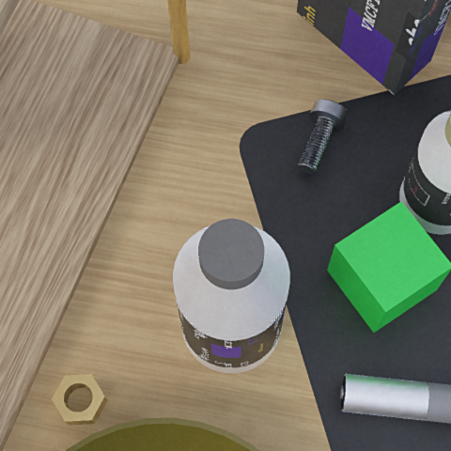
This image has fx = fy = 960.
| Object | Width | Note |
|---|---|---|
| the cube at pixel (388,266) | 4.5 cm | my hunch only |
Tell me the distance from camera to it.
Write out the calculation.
Actual span ≈ 6.0 cm
Edges: (346, 296), (428, 235)
Span in pixels = √((428 − 346)² + (296 − 235)²) = 102 px
Depth = focal length × actual span / span in pixels = 960 × 6.0 / 102 = 56.5 cm
